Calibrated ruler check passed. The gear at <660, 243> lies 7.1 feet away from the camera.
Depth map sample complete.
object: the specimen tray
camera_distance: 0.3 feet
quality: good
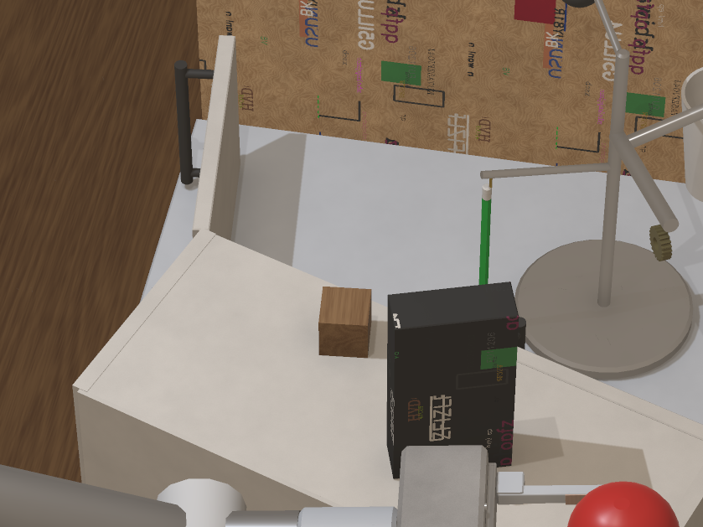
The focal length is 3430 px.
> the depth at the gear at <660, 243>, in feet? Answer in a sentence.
I'll go with the given 7.1 feet.
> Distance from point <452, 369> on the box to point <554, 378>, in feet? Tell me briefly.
Straight line: 0.5 feet.
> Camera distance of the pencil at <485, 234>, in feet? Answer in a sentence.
The depth is 7.4 feet.
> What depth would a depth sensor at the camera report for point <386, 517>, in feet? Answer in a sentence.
That's 6.2 feet.
